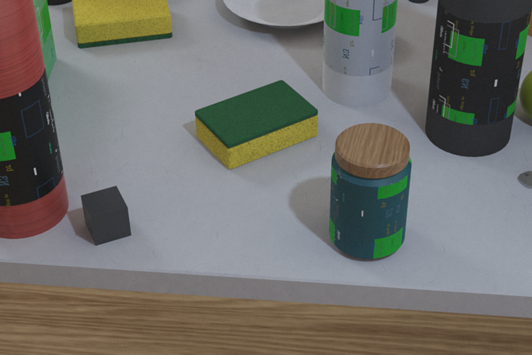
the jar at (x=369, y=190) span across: 2.7 in
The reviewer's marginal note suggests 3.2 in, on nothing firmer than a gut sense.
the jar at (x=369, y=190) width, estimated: 2.7 in
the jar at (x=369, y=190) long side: 4.8 in
